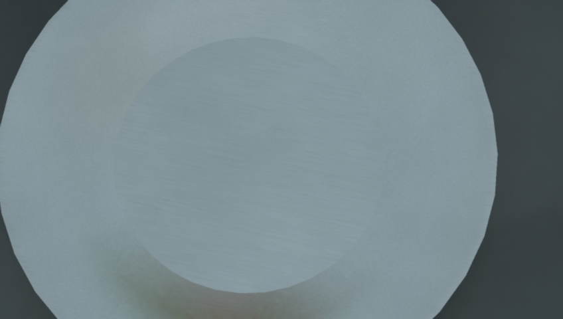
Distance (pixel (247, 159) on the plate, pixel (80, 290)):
87mm
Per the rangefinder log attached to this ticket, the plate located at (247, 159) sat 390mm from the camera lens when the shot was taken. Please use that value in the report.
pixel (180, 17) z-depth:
406mm
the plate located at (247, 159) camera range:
390mm
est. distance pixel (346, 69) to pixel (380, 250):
82mm
